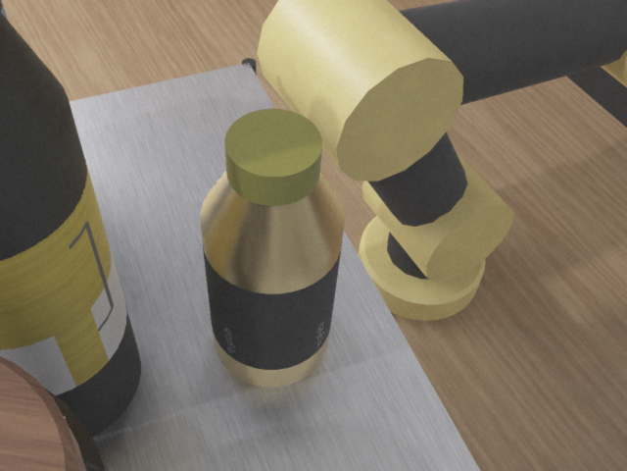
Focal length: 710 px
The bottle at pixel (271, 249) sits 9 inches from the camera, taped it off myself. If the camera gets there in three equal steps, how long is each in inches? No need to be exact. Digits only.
3
